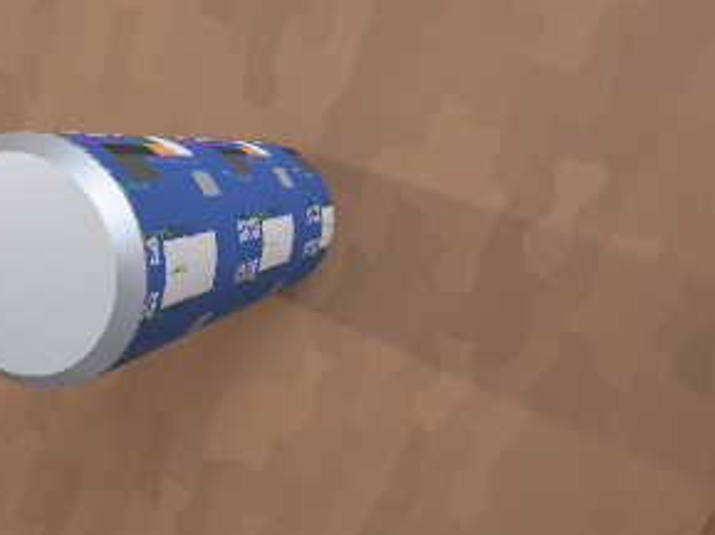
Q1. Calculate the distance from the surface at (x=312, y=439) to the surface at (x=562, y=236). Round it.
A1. 12 cm.

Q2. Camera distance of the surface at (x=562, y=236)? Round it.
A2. 25 cm.

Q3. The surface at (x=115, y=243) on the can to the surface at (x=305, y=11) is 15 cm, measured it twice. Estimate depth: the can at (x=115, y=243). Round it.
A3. 14 cm.

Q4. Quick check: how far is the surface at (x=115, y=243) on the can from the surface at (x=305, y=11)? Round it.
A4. 15 cm.

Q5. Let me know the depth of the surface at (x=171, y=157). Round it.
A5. 18 cm.

